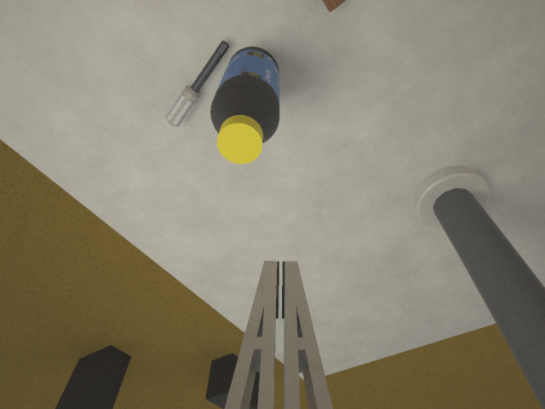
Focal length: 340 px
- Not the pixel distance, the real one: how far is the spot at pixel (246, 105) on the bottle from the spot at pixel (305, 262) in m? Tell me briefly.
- 0.331 m or so.
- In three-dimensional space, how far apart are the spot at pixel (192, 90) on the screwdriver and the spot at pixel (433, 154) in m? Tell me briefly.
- ~0.285 m
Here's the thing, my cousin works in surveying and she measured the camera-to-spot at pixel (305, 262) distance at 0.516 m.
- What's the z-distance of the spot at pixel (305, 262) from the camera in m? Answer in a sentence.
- You said it's 0.516 m.
